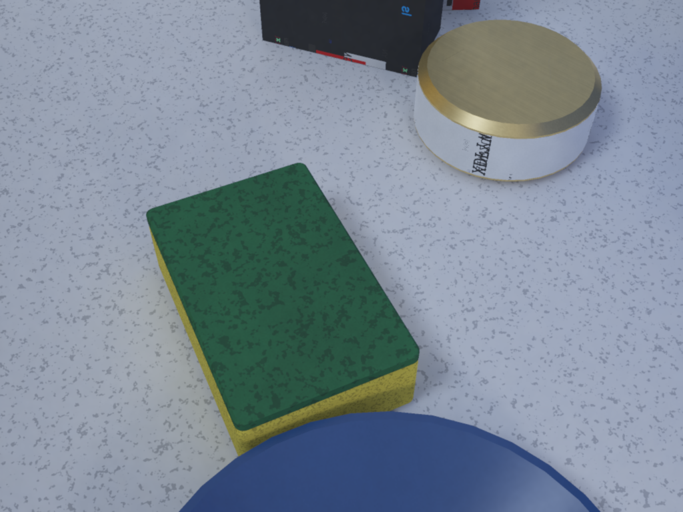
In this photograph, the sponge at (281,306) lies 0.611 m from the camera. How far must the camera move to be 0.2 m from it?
It works out to 0.411 m.
